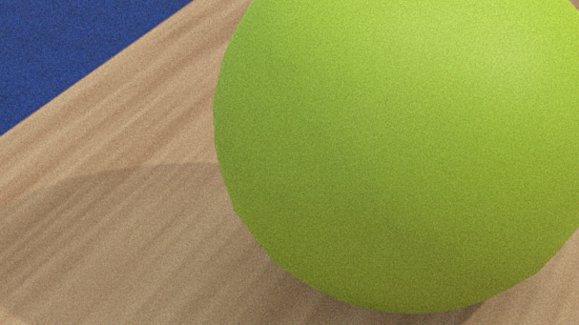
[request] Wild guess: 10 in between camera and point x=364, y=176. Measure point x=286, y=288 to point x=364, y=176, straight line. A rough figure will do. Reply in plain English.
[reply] 2 in or so.
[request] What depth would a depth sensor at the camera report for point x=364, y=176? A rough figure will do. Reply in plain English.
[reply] It's about 8 in away.
